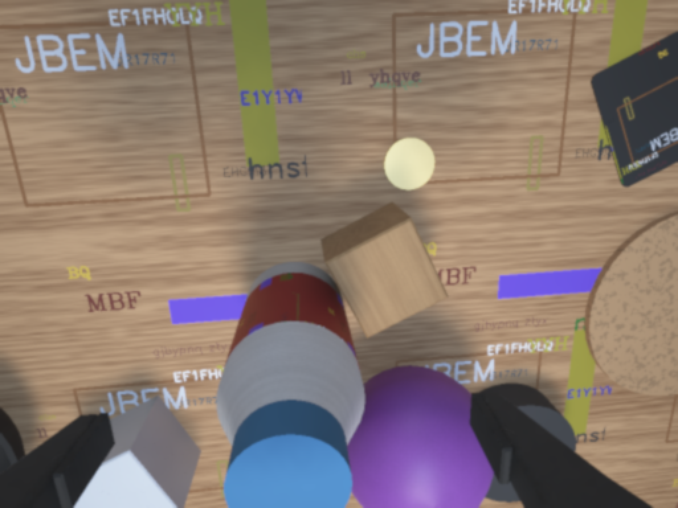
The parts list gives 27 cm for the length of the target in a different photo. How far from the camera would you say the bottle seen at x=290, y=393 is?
approximately 11.2 cm
